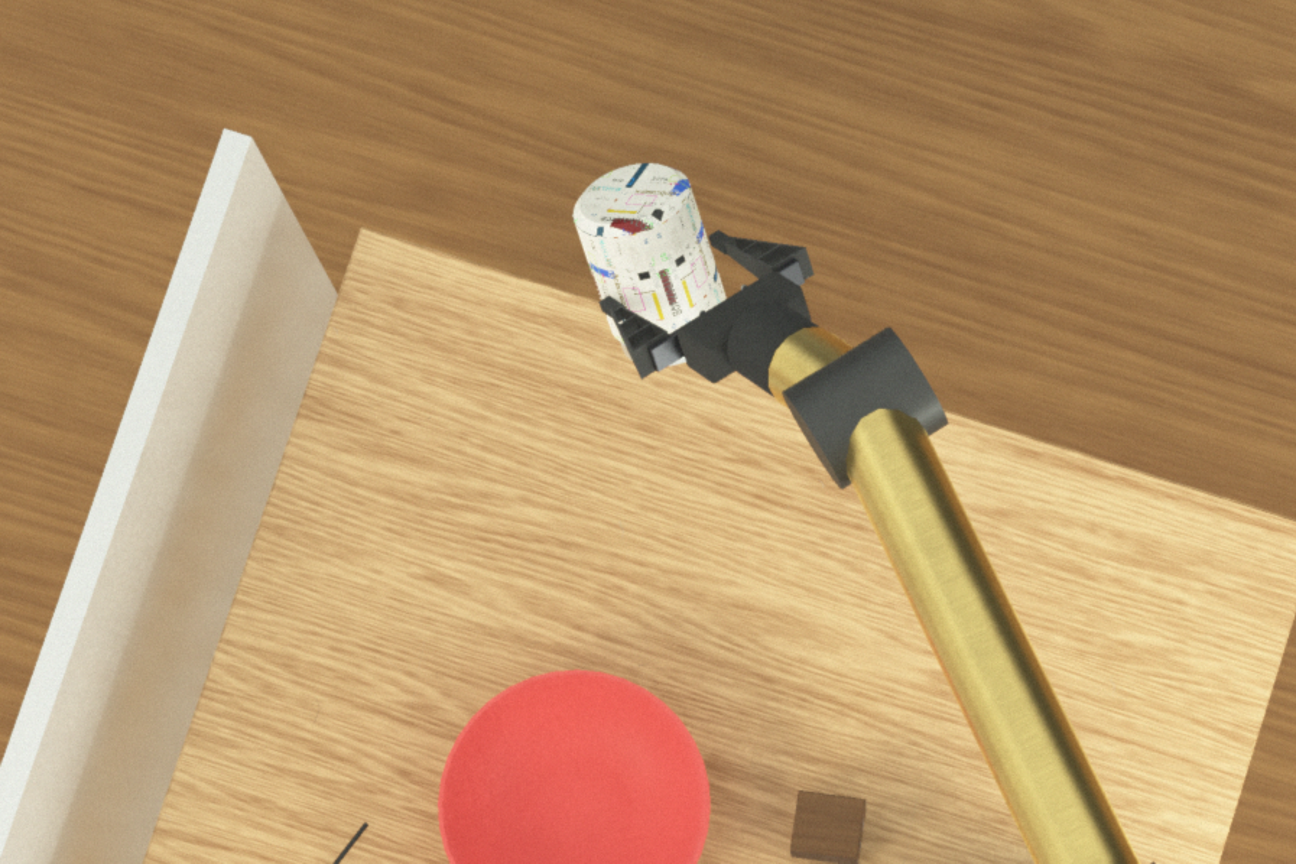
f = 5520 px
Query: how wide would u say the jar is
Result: 0.08m
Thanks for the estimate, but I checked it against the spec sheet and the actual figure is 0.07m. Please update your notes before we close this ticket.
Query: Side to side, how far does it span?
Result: 0.07m
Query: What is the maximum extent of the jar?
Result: 0.1m
